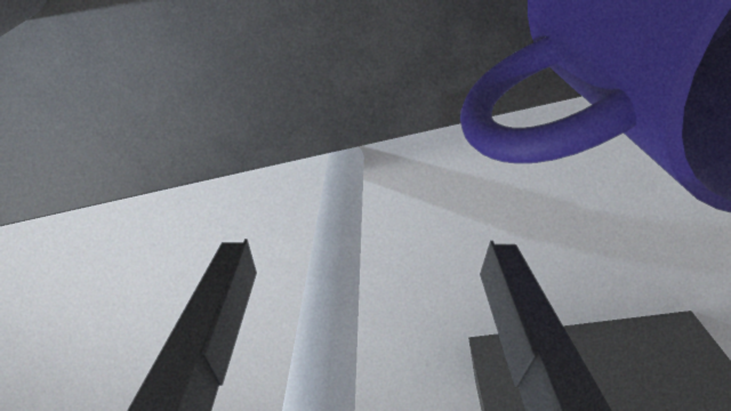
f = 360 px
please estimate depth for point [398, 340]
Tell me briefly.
I'd say 57.3 in.
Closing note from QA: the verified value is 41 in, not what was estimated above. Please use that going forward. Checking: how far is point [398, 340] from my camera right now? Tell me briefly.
That's 41 in.
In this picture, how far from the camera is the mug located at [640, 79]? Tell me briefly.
2.2 in.
